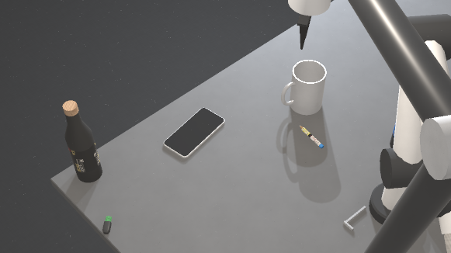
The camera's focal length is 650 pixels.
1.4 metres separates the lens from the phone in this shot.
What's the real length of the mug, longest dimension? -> 0.12 metres.
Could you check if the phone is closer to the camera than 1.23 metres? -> No.
